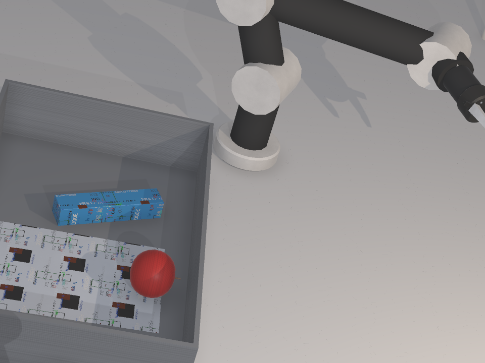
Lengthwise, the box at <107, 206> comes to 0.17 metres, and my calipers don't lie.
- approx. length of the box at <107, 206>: 0.17 metres
